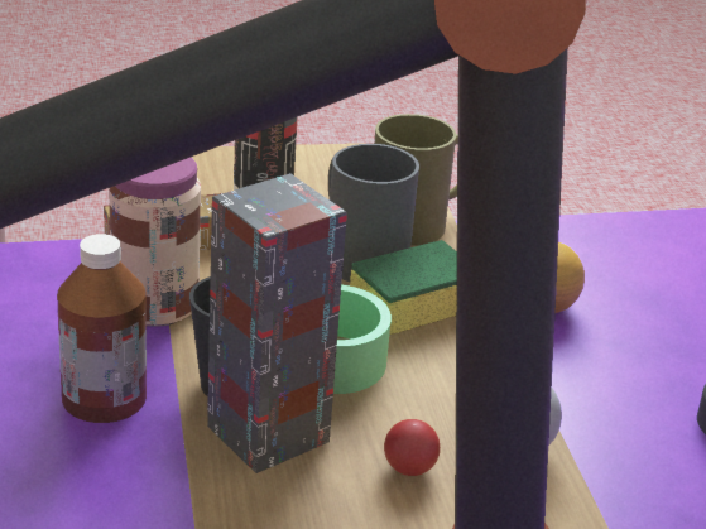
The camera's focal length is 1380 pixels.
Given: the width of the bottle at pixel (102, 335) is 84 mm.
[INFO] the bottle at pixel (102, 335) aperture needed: 84 mm
